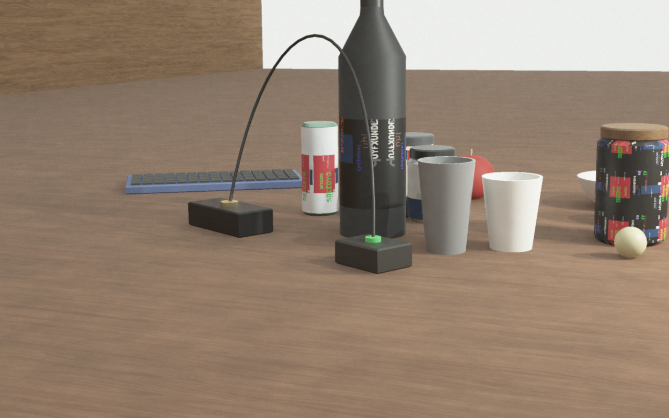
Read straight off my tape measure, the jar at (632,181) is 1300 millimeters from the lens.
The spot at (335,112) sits 3357 millimeters from the camera.
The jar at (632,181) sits 1300 millimeters from the camera.
